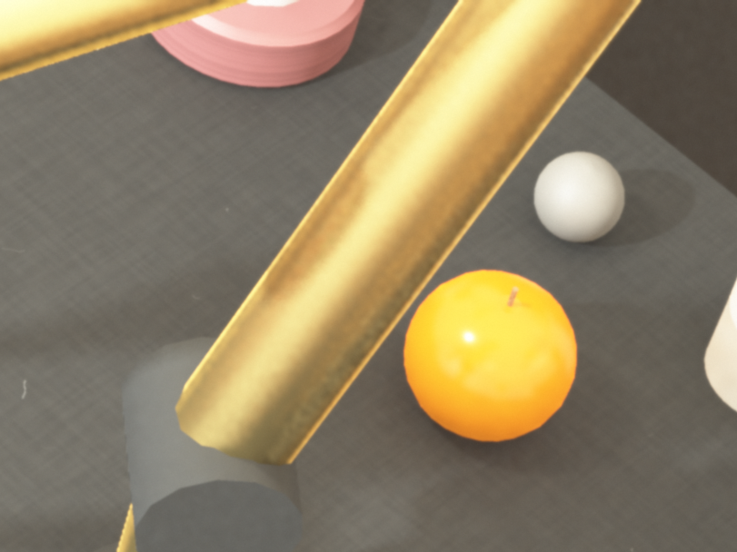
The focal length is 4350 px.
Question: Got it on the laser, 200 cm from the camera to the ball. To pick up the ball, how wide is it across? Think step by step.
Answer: Depth ≈ 200.0 cm (given)
Edges: (547, 228), (610, 165)
Size in pixels = √((610 - 547)² + (228 - 165)²) = 89 px
Physical size = depth · size in pixels / focal length = 200.0 · 89 / 4350 = 4.1 cm
